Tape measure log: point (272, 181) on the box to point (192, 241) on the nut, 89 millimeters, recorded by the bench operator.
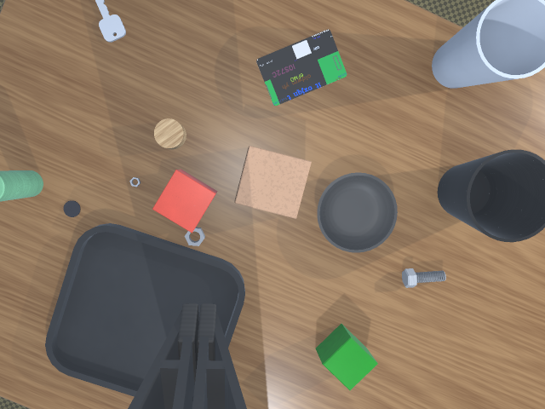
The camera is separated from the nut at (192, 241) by 366 millimeters.
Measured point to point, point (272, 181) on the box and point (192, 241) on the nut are 89 millimeters apart.
